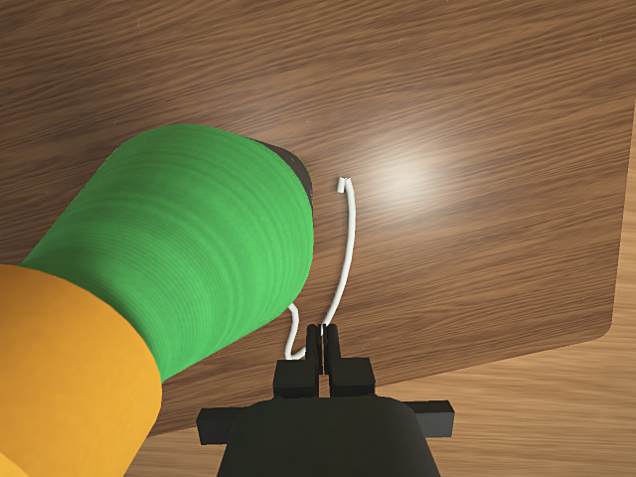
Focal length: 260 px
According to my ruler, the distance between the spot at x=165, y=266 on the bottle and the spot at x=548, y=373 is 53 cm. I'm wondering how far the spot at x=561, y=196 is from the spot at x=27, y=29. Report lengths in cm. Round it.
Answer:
58 cm
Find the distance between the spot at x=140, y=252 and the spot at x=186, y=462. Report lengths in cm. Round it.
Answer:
54 cm
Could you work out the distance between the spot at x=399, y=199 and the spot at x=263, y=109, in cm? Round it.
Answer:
18 cm
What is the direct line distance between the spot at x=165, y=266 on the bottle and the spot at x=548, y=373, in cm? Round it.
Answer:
53 cm
